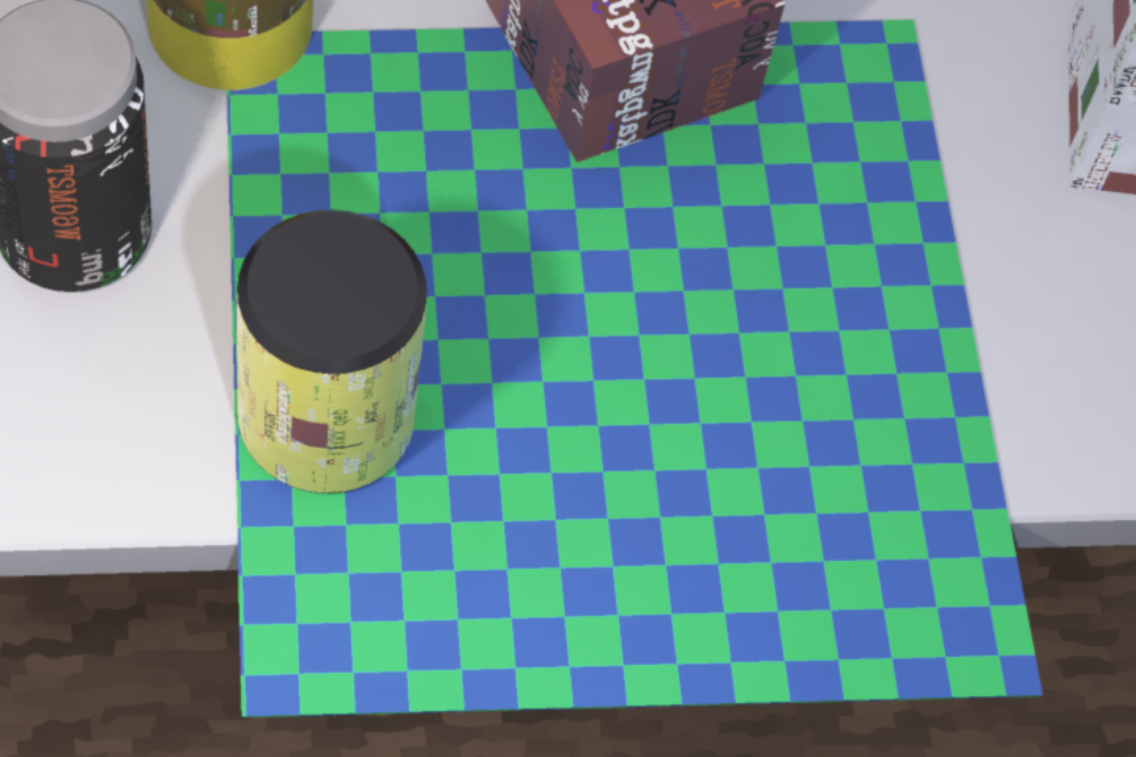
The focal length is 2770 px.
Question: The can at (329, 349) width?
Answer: 7.1 cm

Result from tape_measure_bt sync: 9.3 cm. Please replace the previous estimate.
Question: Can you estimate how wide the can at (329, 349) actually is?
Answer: 9.3 cm

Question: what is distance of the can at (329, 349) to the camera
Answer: 137.7 cm

